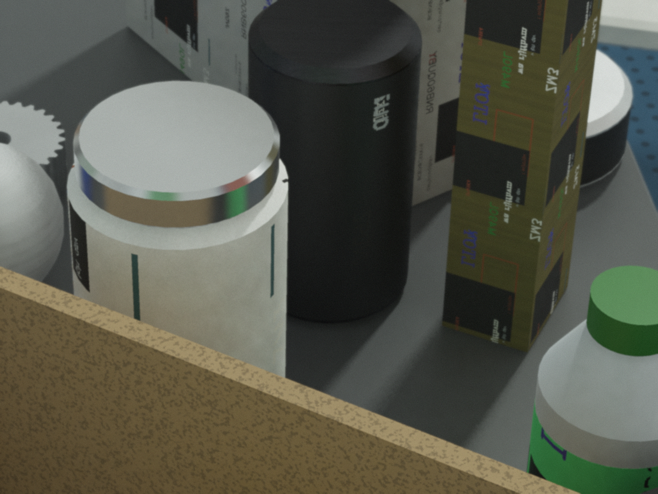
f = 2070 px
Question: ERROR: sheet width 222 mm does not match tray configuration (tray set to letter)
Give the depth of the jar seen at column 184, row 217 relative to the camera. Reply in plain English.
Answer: Close to 683 mm.

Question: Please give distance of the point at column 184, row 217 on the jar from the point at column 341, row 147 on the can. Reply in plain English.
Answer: Straight line: 110 mm.

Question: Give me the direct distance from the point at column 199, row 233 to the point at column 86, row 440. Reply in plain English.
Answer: About 78 mm apart.

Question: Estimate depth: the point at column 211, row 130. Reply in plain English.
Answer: Roughly 707 mm from the viewpoint.

